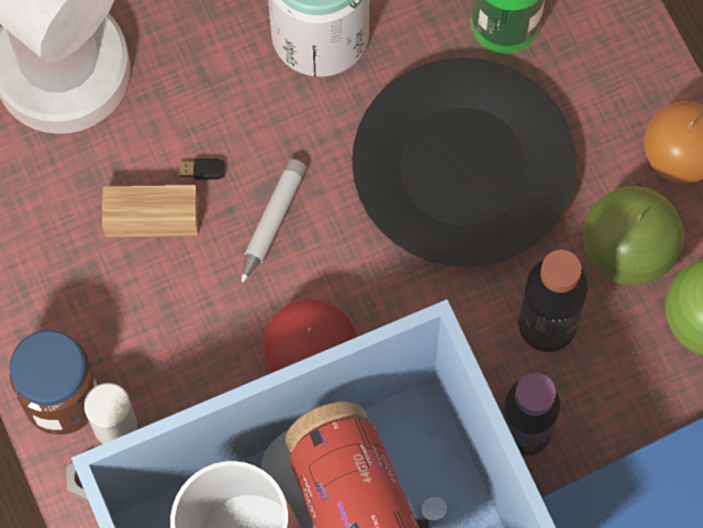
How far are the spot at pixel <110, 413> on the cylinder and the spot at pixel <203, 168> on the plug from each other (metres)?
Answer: roughly 0.24 metres
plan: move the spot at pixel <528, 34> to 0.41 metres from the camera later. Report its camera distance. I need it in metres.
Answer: roughly 1.95 metres
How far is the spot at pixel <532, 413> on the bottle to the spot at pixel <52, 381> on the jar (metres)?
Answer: roughly 0.37 metres
